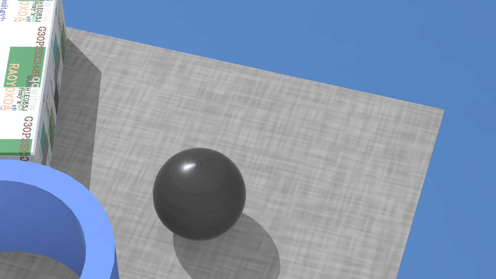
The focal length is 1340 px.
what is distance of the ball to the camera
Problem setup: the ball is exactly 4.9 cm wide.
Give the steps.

True size ≈ 4.9 cm (your figure)
Endpoints: (152, 194), (245, 194)
Size in the image = 245 − 152 = 93 px
Distance = focal length × true size ÷ size in the image = 1340 × 4.9 ÷ 93 = 70.6 cm
